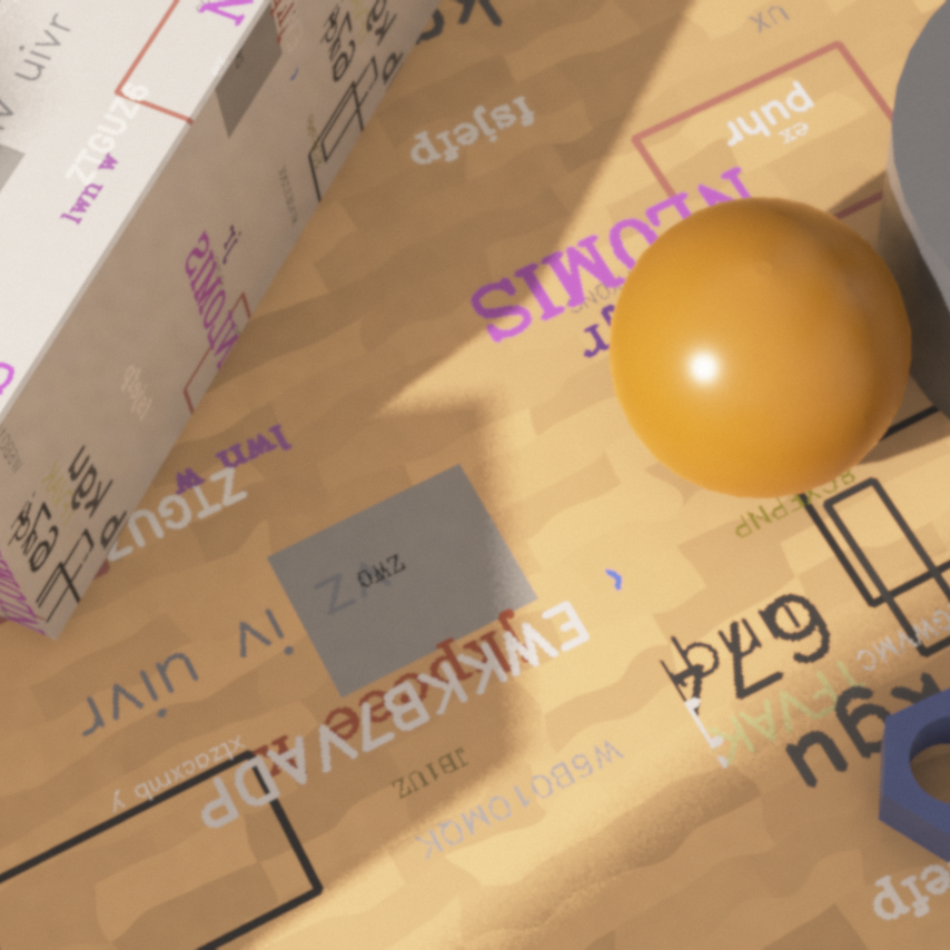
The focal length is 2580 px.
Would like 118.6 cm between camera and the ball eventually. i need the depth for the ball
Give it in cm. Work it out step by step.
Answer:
Physical span ≈ 5.5 cm
Edges: (610, 347), (910, 347)
Span in the image = 910 - 610 = 300 px
Depth = focal length * physical span / span in the image = 2580 * 5.5 / 300 = 47.3 cm
